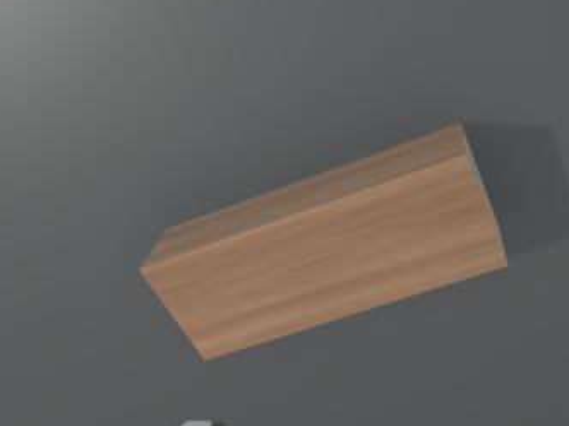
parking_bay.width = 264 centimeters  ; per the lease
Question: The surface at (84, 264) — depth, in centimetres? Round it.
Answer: 27

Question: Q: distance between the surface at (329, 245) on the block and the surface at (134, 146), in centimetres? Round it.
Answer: 8

